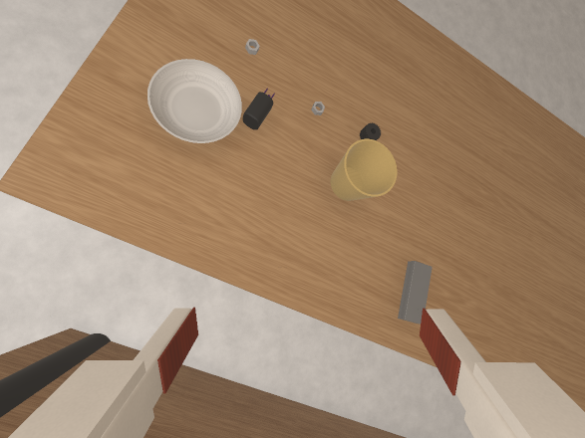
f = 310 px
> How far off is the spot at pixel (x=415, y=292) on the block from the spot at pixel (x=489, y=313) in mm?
190 mm
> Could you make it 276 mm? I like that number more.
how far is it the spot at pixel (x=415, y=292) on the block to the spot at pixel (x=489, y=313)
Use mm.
190 mm
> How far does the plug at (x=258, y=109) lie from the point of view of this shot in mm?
473 mm
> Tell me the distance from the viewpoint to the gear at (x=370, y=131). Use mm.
539 mm
